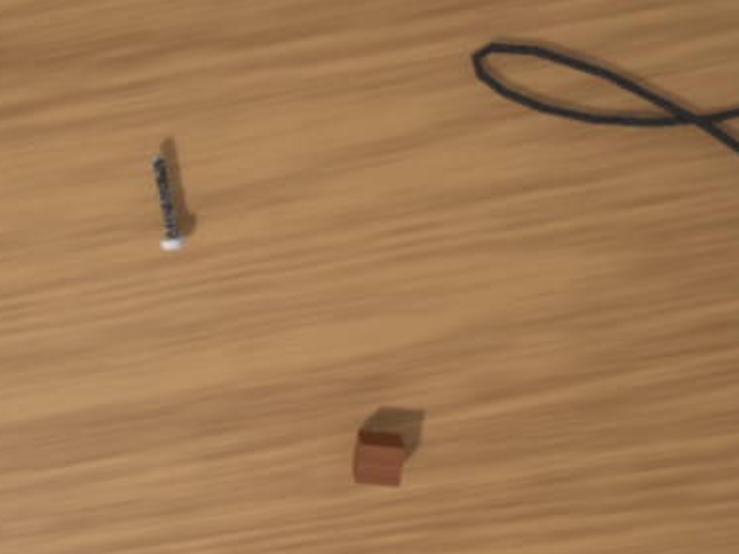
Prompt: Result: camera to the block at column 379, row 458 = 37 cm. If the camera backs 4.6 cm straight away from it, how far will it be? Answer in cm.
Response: 41.6 cm

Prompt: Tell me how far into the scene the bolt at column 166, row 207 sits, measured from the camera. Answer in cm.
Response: About 33.1 cm

